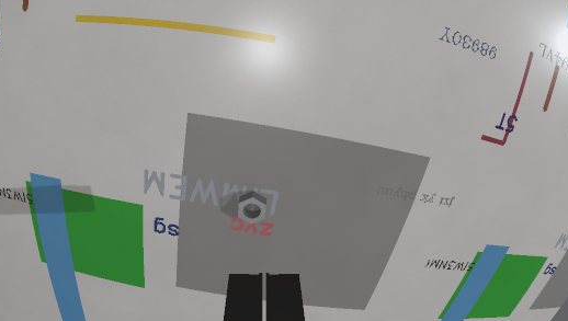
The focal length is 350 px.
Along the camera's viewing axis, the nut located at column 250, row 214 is 16.5 centimeters out.
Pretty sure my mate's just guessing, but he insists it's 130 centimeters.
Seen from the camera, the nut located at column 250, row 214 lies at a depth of 16.5 centimeters.
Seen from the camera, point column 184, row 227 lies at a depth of 17.1 centimeters.
